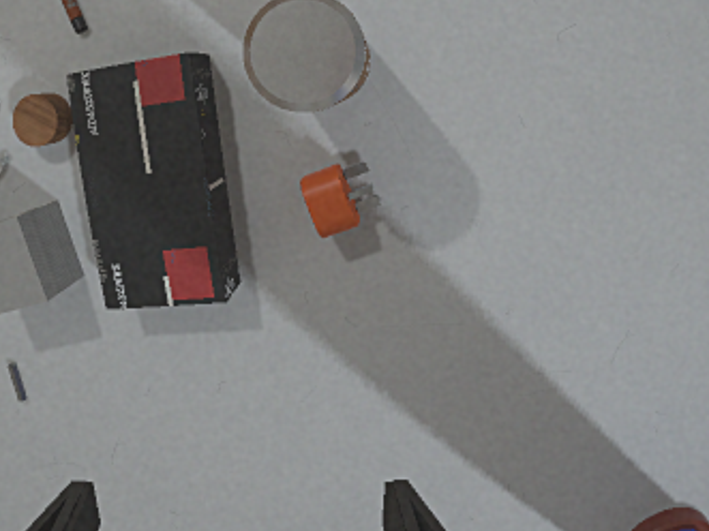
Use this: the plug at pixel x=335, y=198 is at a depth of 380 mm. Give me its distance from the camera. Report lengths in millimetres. 380 mm
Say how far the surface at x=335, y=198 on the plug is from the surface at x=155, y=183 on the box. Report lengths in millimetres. 109 mm
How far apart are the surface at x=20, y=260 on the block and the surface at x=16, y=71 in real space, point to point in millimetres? 139 mm
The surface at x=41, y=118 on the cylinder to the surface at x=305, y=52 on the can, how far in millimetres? 223 mm
